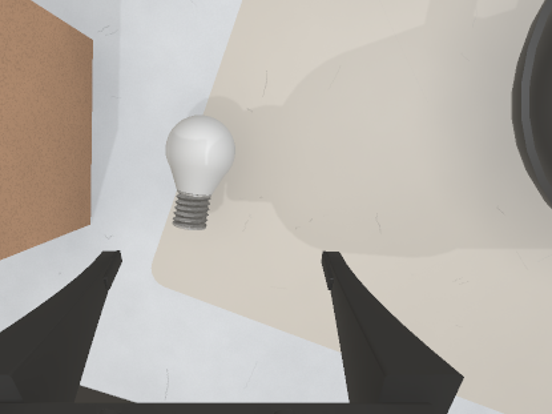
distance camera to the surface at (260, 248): 0.196 meters
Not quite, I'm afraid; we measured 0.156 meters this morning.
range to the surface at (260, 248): 0.156 meters
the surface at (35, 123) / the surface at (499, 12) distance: 0.171 meters
